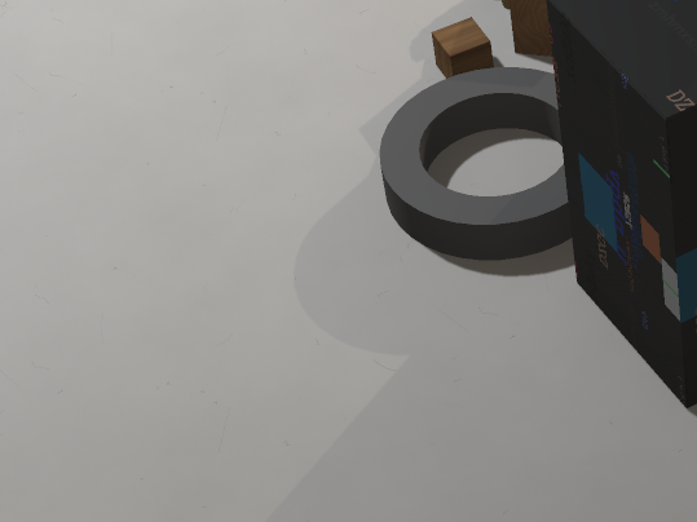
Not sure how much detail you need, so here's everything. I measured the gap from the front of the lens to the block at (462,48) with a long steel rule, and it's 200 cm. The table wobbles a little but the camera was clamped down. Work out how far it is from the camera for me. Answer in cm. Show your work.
Distance from the camera = 200.0 cm (as stated)
There's nothing to calculate: the depth is 200.0 cm.
